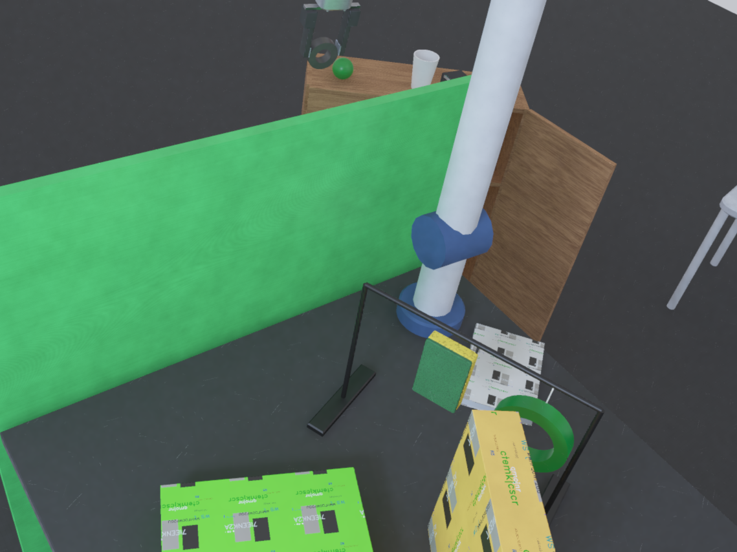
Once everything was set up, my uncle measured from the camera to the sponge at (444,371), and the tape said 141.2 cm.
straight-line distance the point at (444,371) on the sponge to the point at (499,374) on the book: 40 cm.
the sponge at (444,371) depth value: 141.2 cm.
